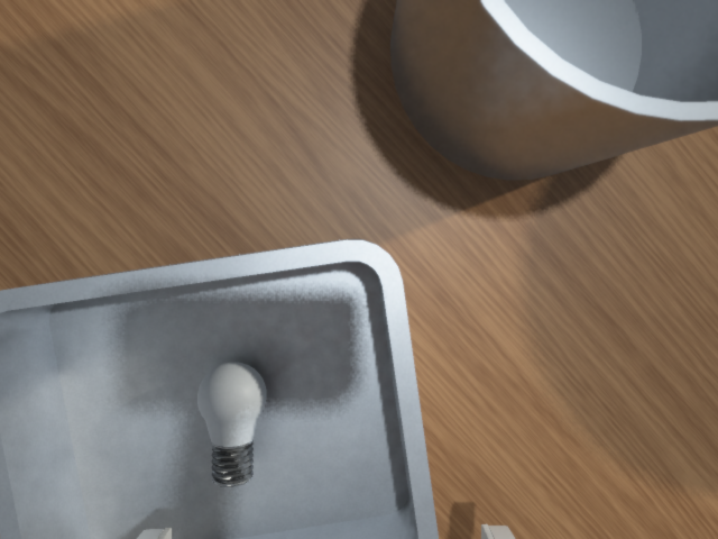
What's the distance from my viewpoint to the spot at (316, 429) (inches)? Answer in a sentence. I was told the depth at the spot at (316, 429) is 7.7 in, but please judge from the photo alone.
The distance between the lens and the spot at (316, 429) is 7.5 in.
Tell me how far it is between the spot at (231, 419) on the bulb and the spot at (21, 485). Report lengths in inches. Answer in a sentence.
Measured point to point, the spot at (231, 419) on the bulb and the spot at (21, 485) are 2.5 in apart.
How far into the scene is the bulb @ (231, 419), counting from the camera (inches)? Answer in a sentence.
Seen from the camera, the bulb @ (231, 419) lies at a depth of 6.6 in.
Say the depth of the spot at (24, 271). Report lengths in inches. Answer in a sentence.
The spot at (24, 271) sits 7.4 in from the camera.
